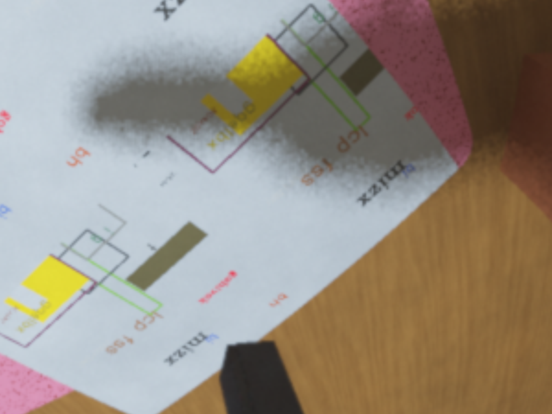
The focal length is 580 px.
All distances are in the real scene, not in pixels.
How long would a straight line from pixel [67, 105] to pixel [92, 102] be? Approximately 0.9 cm
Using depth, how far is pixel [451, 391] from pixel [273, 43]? Approximately 28.8 cm
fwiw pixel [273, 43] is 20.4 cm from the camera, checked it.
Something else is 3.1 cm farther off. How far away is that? 23.5 cm
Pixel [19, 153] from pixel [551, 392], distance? Approximately 45.7 cm
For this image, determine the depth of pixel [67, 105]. Approximately 19.1 cm
